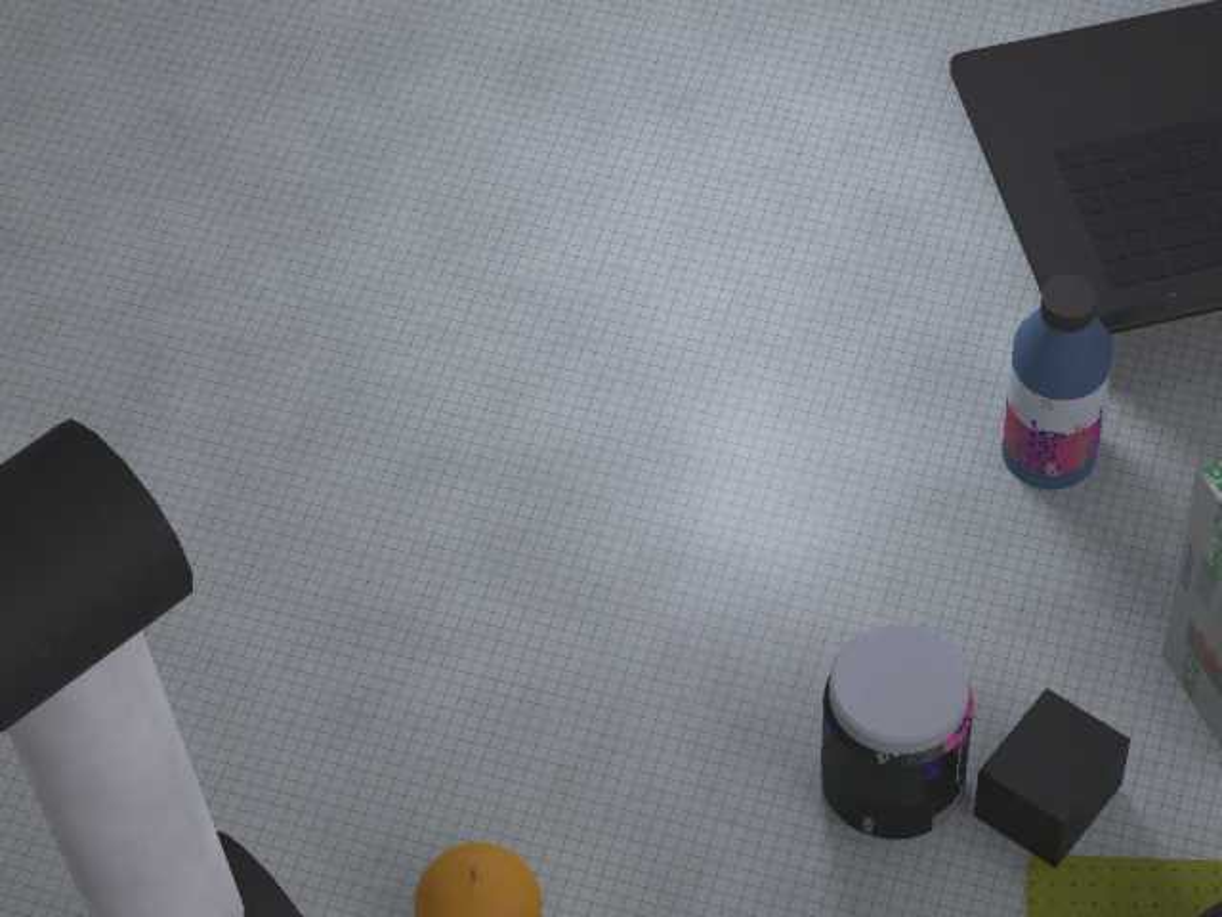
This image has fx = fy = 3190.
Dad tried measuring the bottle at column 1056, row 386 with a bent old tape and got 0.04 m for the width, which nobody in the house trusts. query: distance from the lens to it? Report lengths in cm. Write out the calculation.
Real span: about 5.2 cm
Edge pixels: (1011, 376), (1106, 388)
Apparent span = sqrt((1106 - 1011)^2 + (388 - 376)^2) = 96 px
Depth = focal length * real span / apparent span = 3190 * 5.2 / 96 = 172.8 cm
